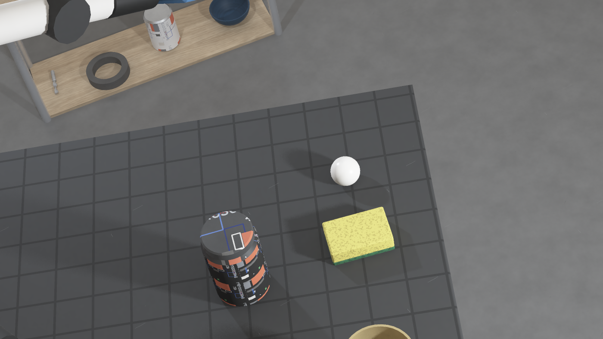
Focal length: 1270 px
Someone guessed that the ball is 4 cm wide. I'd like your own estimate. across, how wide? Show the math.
Distance from the camera: about 177.3 cm
Endpoints: (330, 171), (359, 171)
Apparent span = 359 - 330 = 29 px
Physical span = distance from the camera * apparent span / focal length = 177.3 * 29 / 1270 = 4.0 cm
